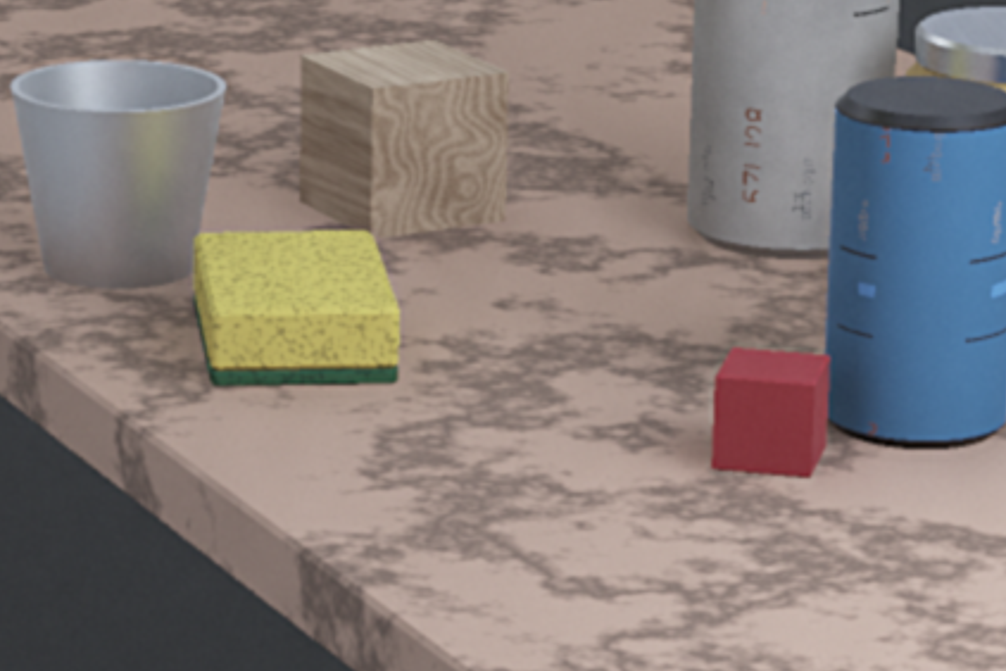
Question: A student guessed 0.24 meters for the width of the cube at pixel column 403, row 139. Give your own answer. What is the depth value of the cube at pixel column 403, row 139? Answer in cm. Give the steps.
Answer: True span ≈ 8.7 cm
Endpoints: (300, 139), (505, 139)
Span in pixels = 505 − 300 = 205 px
Focal length ≈ 4710 px
Distance = focal length × true span / span in pixels = 4710 × 8.7 / 205 = 199.9 cm
